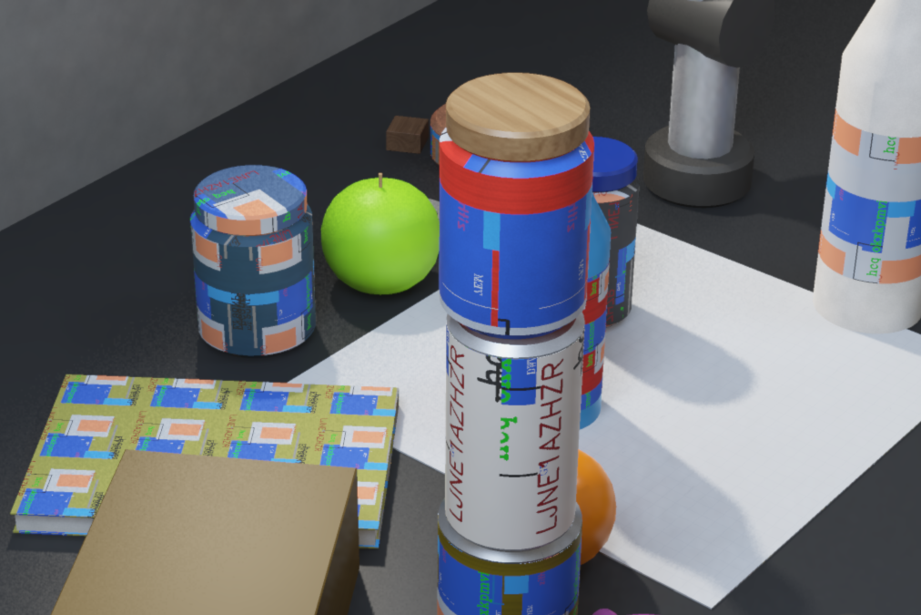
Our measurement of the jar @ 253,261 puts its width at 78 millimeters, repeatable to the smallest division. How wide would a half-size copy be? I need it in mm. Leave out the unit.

39

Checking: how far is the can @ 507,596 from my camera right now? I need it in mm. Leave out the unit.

999

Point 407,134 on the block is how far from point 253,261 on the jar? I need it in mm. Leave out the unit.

325

